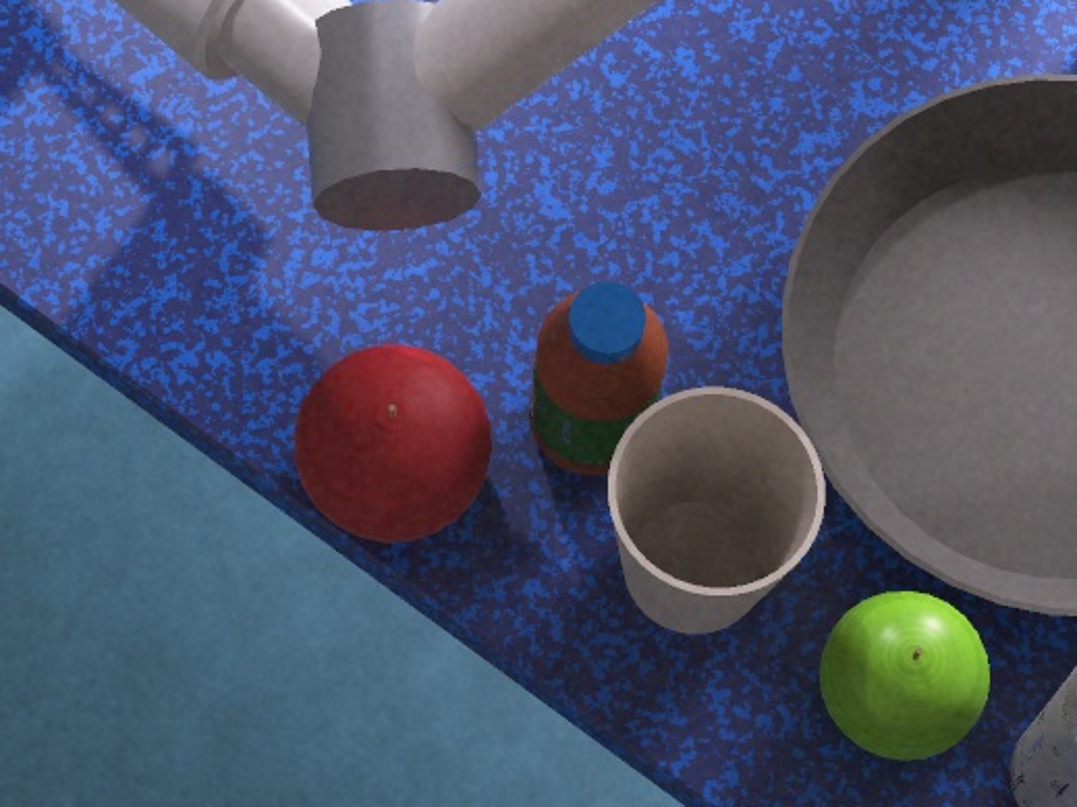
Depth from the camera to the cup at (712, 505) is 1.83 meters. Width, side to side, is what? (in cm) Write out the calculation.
Distance = 183.0 cm, as given
Opposite edges: (626, 580), (789, 417)
Size in the image = sqrt((789 - 626)^2 + (580 - 417)^2) = 231 px
Focal length: about 3360 px
Real size = distance * size in the image / focal length = 183.0 * 231 / 3360 = 12.6 cm
